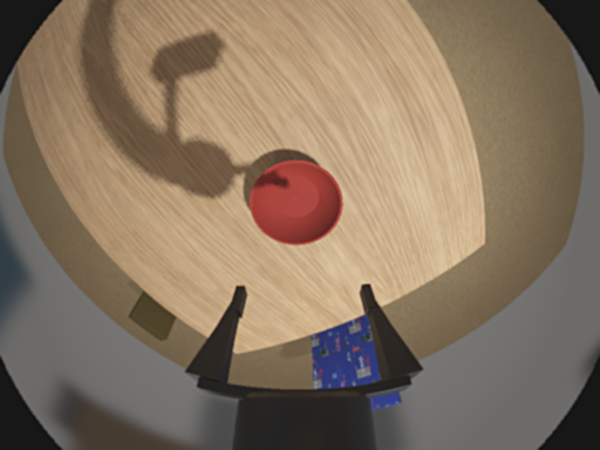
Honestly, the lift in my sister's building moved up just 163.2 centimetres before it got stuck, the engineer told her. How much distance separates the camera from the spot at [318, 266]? 30.1 centimetres
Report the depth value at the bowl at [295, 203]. 24.4 centimetres
